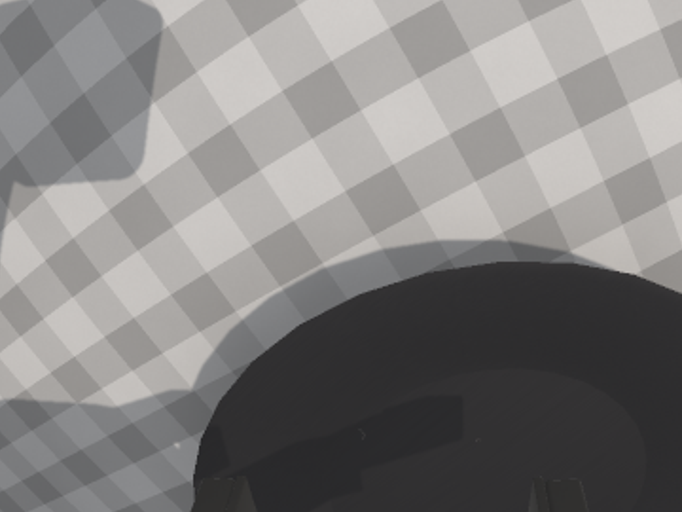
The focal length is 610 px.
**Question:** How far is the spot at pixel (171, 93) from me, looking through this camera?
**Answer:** The camera is 5 inches from the spot at pixel (171, 93).

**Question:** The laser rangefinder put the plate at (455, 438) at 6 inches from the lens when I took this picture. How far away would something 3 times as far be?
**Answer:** That would be 18 inches.

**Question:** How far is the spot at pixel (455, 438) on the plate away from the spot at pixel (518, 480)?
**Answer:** I get 1 inch.

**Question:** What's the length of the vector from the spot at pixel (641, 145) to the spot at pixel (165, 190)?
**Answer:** Straight line: 4 inches.

